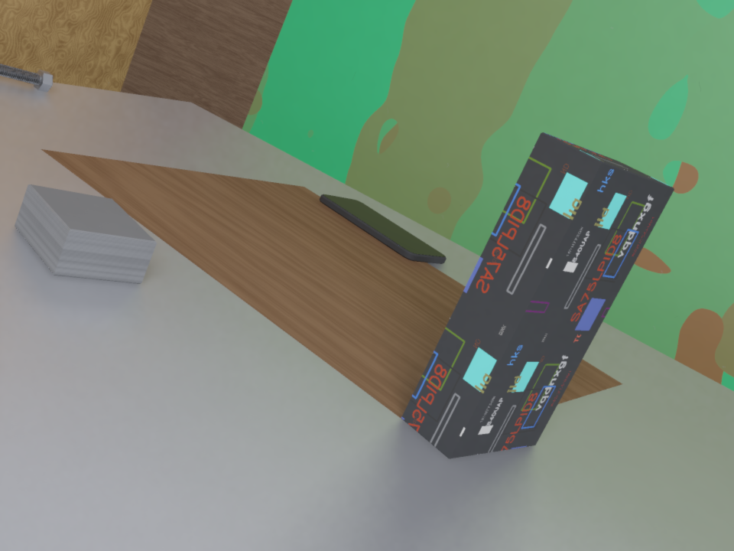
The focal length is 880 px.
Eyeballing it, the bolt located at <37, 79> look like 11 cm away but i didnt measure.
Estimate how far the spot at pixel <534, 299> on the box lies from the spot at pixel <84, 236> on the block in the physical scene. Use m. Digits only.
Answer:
0.258
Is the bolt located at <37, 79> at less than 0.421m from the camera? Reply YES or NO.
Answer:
NO.
